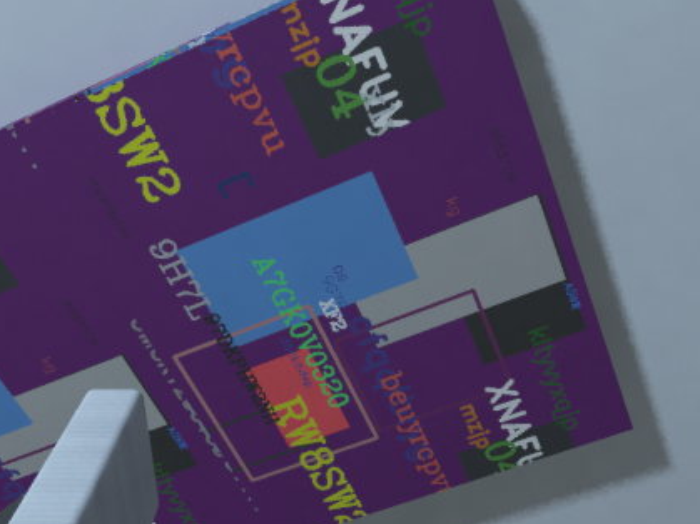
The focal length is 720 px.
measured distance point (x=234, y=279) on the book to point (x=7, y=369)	6.2 cm
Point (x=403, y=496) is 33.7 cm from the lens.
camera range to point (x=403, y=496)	33.7 cm
